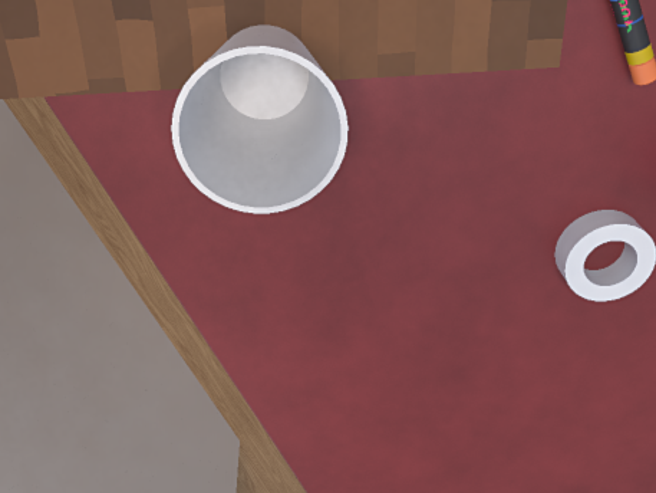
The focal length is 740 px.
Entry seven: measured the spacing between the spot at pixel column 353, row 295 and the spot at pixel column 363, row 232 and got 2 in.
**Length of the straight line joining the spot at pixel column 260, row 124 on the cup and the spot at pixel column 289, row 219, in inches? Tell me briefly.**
2.9 in

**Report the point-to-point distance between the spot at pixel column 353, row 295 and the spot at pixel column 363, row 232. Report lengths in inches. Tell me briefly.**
Straight line: 2 in.

